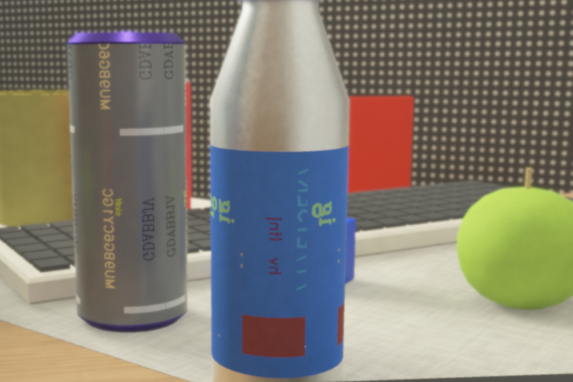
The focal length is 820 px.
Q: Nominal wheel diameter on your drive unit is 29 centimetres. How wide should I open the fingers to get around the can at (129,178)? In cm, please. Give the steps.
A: Distance ≈ 37.0 cm
Edges: (72, 182), (186, 181)
Span in pixels = √((186 − 72)² + (182 − 181)²) = 114 px
Real span = distance × span in pixels ÷ focal length = 37.0 × 114 ÷ 820 = 5.1 cm
